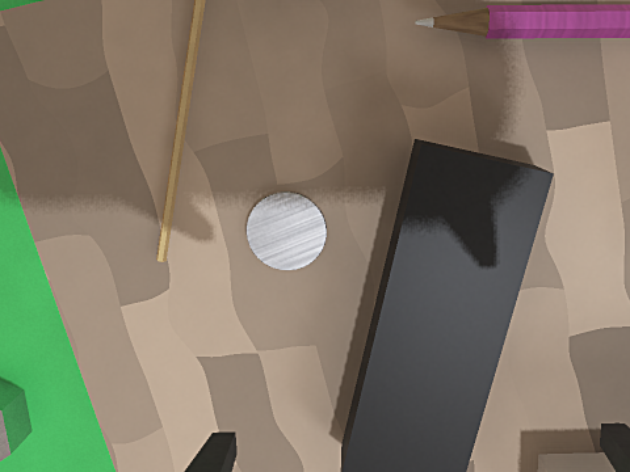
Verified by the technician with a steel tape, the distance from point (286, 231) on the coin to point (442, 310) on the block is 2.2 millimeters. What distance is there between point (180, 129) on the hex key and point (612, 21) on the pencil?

123 millimeters

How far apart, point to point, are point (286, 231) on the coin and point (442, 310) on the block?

I think there's been a mix-up: it looks like 52 millimeters, not 2.2 millimeters.

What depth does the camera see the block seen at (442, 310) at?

176 millimeters

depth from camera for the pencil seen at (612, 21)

165 millimeters

